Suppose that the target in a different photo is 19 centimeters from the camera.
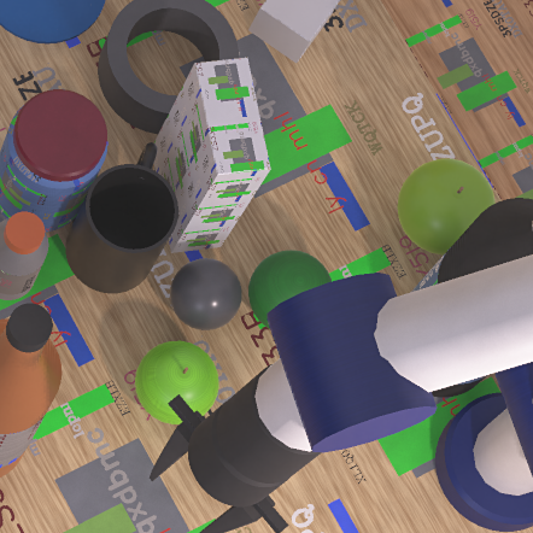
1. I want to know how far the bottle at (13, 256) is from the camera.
212 centimeters
